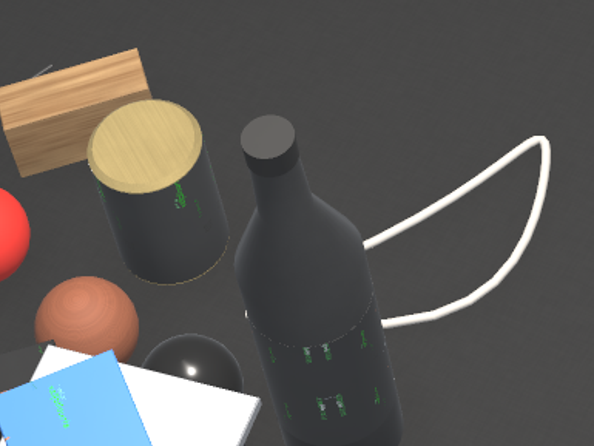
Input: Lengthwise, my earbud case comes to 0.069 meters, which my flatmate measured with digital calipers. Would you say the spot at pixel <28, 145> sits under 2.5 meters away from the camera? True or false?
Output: True.
